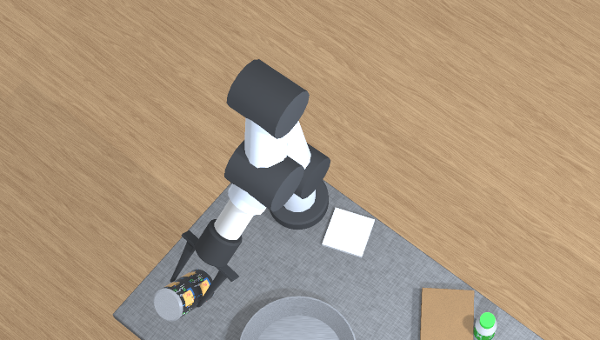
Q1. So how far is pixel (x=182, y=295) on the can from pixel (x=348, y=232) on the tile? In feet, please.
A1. About 1.5 feet

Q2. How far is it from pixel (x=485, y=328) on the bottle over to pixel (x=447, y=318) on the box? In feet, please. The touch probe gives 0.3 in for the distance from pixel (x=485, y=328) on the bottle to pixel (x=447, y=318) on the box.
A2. About 0.3 feet, going by the photo. Is 0.3 in a typo?

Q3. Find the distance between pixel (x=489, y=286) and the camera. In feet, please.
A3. About 12 feet

